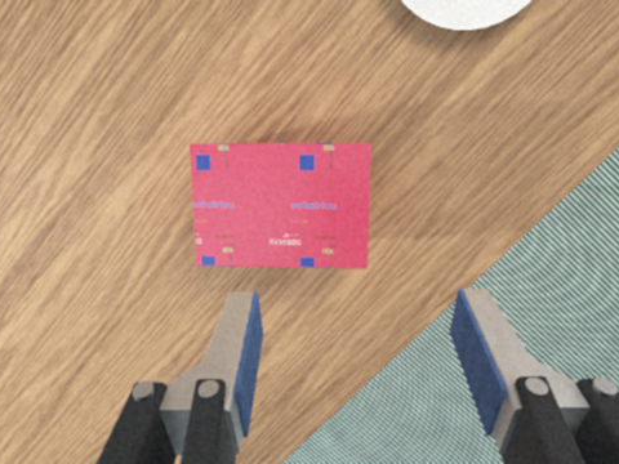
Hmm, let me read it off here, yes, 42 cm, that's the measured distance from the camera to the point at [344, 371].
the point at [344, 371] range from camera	42 cm.
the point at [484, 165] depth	37 cm.
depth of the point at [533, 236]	100.1 cm.
